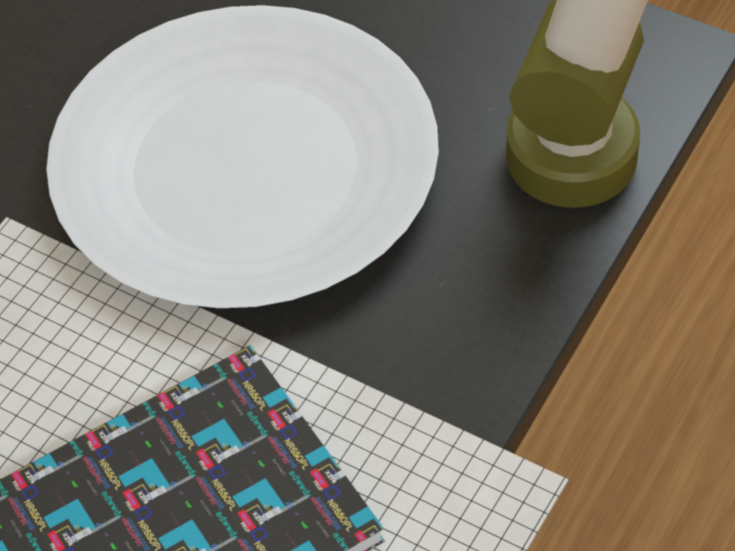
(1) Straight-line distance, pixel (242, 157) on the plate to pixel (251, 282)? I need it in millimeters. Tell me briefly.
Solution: 116 millimeters
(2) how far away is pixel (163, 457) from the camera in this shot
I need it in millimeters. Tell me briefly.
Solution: 1161 millimeters, roughly.
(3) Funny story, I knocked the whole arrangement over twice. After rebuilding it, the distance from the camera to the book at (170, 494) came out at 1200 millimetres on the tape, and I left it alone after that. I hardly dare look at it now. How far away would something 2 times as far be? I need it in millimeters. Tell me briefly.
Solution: Going by the figure you gave, it's 2400 millimeters.
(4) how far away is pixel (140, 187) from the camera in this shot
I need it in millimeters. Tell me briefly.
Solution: 1368 millimeters.
